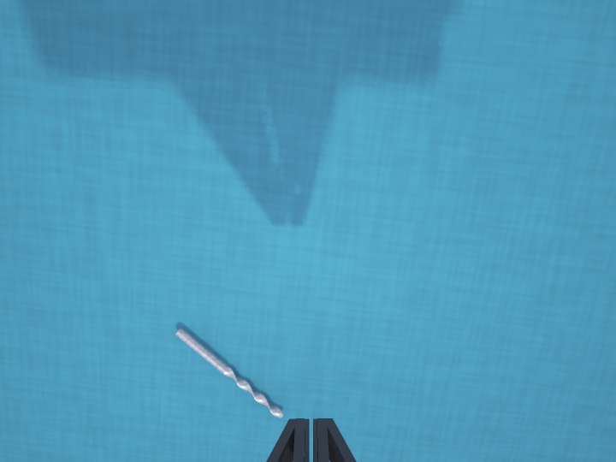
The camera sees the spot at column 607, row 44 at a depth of 4.9 in.
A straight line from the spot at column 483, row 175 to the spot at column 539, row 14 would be 1.9 in long.
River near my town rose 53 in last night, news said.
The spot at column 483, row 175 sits 5.3 in from the camera.
